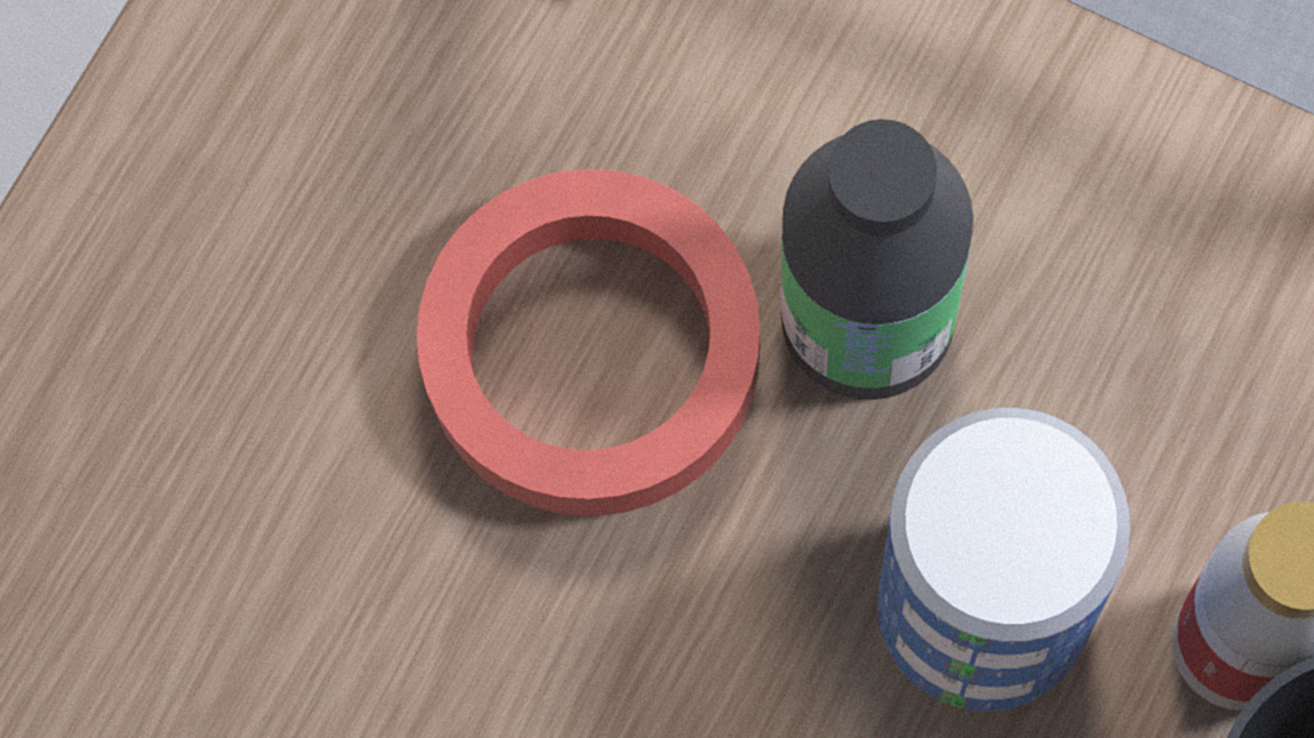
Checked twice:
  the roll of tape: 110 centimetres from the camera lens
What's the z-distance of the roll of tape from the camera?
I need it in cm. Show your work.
Distance ≈ 110.0 cm (as stated)
Answer: 110.0 cm
